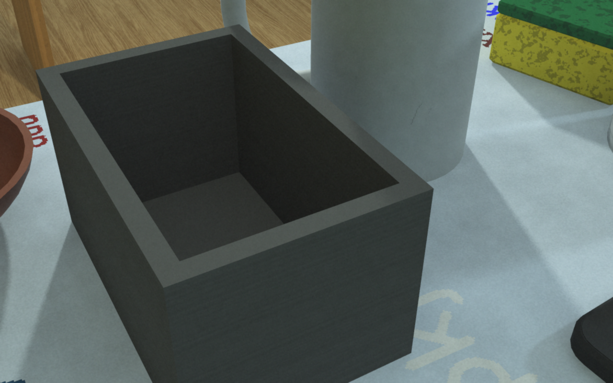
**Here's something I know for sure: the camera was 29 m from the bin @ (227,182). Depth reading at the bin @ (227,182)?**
It looks closer to 28.8 cm, so I'd double-check that 29 m.

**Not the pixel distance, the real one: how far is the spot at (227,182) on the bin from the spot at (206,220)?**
2.4 cm

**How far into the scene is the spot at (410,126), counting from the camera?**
27.5 cm

